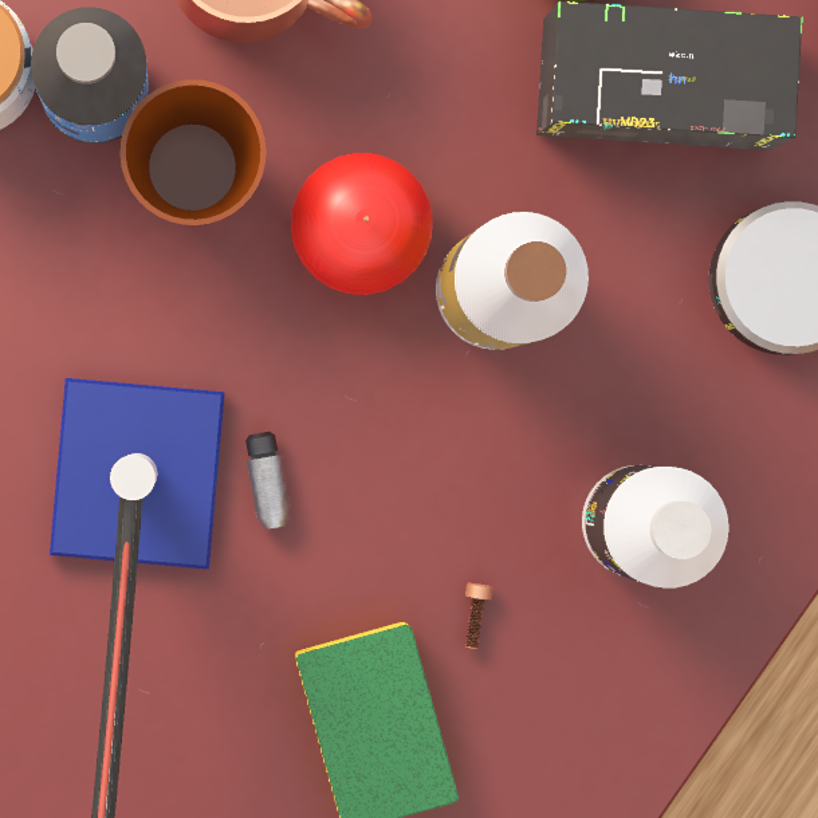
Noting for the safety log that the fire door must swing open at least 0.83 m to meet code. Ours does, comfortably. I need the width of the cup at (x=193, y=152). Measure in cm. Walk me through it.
Distance from the camera ≈ 172.8 cm
Edge pixels: (121, 152), (264, 152)
Span in the image = 264 − 121 = 143 px
Focal length ≈ 3180 px
Physical span = distance from the camera × span in the image / focal length = 172.8 × 143 / 3180 = 7.8 cm
